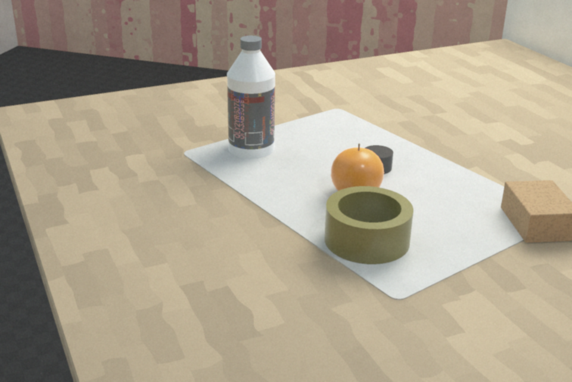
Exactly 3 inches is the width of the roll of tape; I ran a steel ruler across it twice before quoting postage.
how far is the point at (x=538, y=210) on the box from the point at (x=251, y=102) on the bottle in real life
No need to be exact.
About 13 inches.
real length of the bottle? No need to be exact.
About 5 inches.
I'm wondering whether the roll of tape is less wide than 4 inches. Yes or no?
Yes.
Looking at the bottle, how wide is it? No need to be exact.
About 2 inches.
